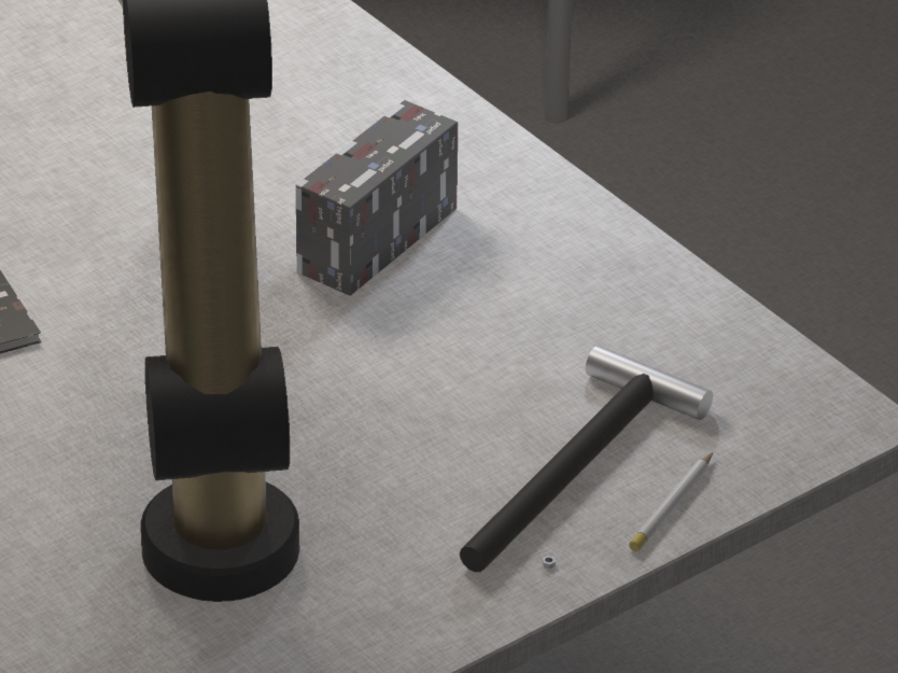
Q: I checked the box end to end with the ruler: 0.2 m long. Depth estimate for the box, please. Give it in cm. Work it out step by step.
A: True size = 20.0 cm (as stated)
Edge pixels: (296, 262), (458, 129)
Size in pixels = sqrt((458 - 296)^2 + (262 - 129)^2) = 210 px
Focal length ≈ 4180 px
Distance from the camera = focal length * true size / size in pixels = 4180 * 20.0 / 210 = 398.1 cm
